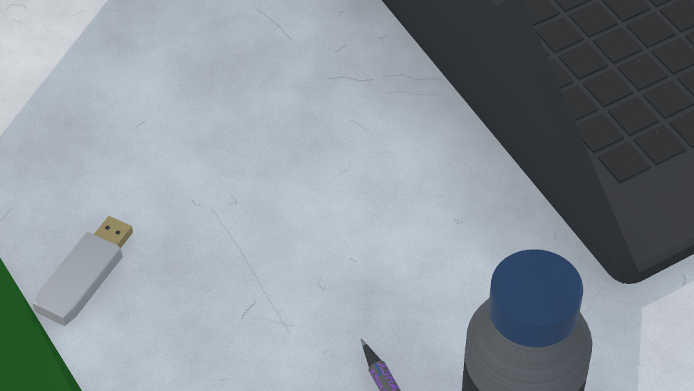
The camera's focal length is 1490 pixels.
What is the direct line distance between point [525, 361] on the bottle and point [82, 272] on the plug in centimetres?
Around 20.9 cm.

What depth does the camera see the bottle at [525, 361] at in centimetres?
Around 48.8 cm.

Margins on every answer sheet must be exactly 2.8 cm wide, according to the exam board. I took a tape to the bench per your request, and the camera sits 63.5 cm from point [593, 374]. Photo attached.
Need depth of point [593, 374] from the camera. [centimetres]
63.5 cm.

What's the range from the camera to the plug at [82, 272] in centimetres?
Around 66.3 cm.

